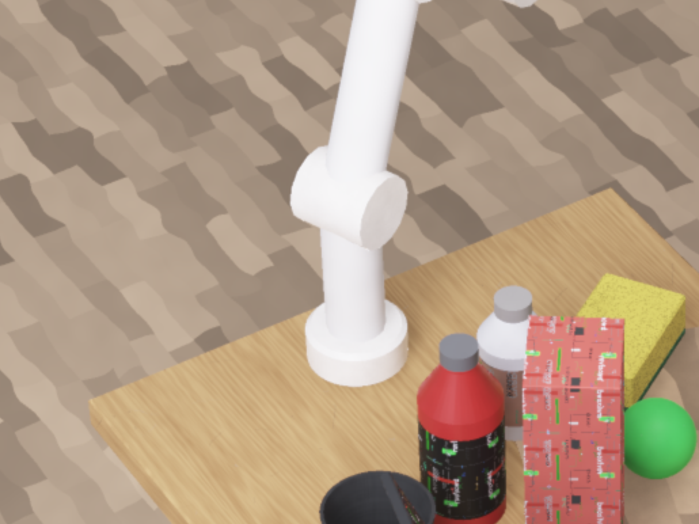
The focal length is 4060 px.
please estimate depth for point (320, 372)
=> 3.27 m
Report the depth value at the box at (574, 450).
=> 2.99 m
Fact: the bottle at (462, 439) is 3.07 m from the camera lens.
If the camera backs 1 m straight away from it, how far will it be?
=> 4.07 m
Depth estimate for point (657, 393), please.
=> 3.25 m
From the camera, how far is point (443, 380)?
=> 3.06 m
